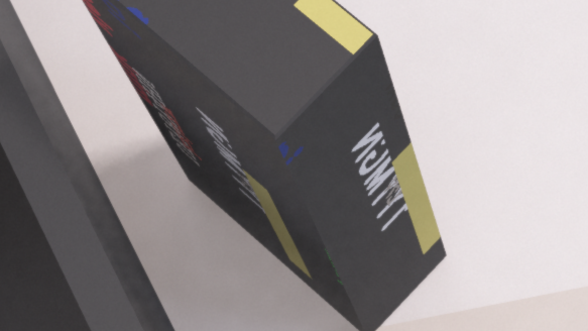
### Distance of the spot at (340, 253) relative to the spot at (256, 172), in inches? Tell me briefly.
About 1.7 inches, straight-line.

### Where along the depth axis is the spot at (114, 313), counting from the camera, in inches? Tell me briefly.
Looks like 23.7 inches.

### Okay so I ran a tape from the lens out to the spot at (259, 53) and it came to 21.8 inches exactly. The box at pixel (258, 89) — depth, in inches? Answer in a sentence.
The depth is 21.7 inches.

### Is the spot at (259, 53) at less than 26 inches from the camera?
yes

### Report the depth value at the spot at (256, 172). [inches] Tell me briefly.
24 inches.

